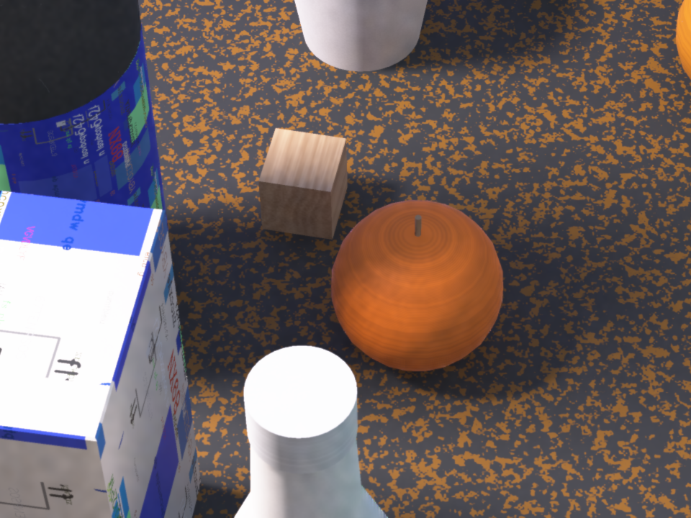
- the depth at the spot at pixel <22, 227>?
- 66.5 cm
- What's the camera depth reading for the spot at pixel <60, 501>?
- 64.3 cm
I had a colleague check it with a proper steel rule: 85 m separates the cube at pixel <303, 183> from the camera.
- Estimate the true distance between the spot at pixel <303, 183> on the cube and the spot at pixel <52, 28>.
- 19.7 cm
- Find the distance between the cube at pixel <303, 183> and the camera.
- It looks closer to 85.3 cm, so I'd double-check that 85 m.
